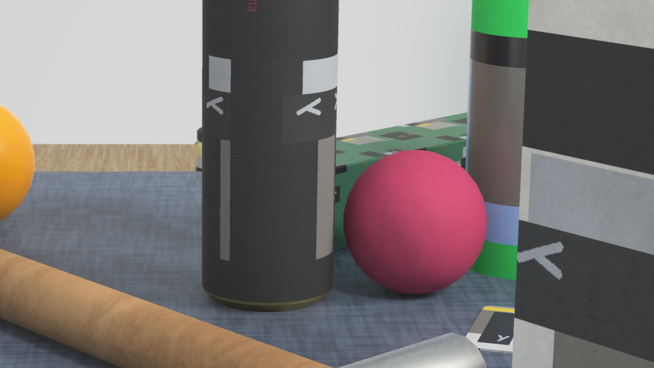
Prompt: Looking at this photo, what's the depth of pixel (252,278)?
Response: approx. 0.644 m

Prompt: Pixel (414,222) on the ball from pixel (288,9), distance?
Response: approx. 0.097 m

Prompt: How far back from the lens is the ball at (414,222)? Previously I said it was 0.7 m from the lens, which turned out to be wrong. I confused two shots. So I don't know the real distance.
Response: approx. 0.646 m

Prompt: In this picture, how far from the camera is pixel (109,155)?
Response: approx. 4.962 m

